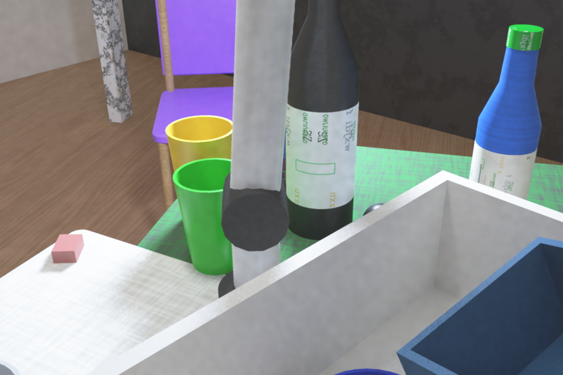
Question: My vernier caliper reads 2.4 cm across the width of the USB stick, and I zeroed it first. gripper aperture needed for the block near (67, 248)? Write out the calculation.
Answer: Depth ≈ 64.2 cm
Opposite edges: (52, 249), (82, 248)
Apparent size = √((82 − 52)² + (249 − 248)²) = 30 px
Focal length ≈ 610 px
Actual size = depth × apparent size ÷ focal length = 64.2 × 30 ÷ 610 = 3.2 cm
